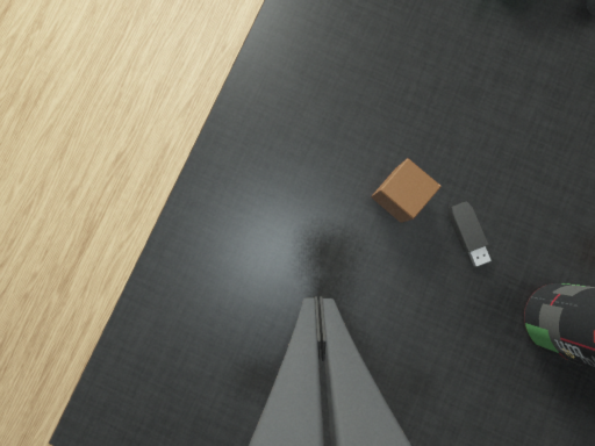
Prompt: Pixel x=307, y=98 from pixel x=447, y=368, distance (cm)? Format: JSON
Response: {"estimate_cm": 23.5}

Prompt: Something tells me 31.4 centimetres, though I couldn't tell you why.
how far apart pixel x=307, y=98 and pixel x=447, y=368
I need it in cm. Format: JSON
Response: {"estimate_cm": 23.5}

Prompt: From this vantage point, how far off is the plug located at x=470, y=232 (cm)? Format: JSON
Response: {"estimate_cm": 25.5}

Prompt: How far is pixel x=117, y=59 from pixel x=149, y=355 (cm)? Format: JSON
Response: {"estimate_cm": 94.1}

